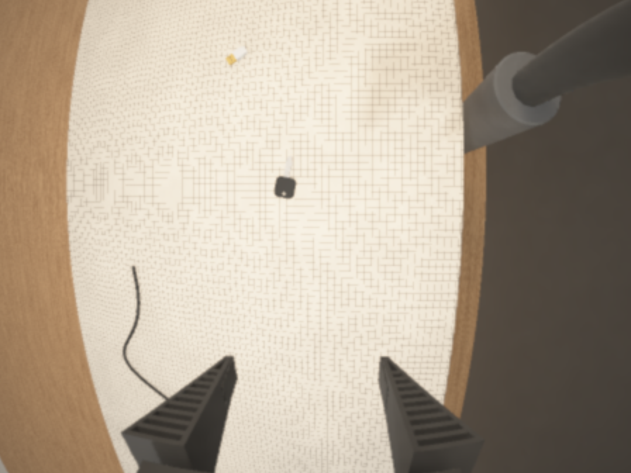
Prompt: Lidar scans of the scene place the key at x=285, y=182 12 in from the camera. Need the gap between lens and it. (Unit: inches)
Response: 12 in

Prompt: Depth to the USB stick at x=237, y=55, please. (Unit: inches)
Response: 12 in

